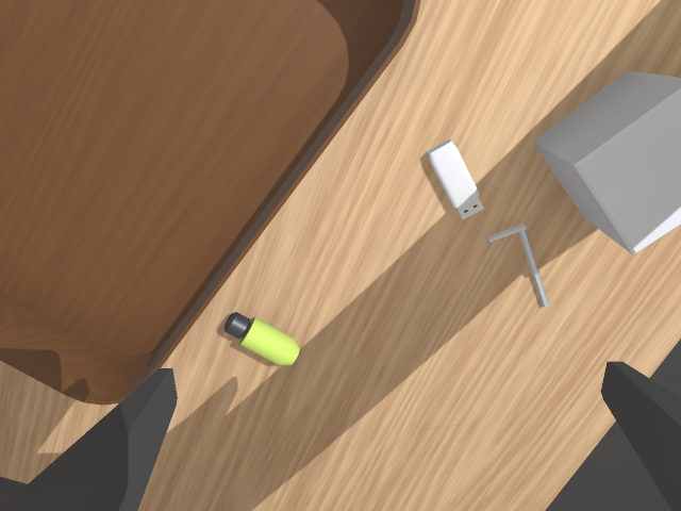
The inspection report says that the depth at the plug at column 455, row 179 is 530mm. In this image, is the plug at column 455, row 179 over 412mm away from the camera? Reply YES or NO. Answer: YES
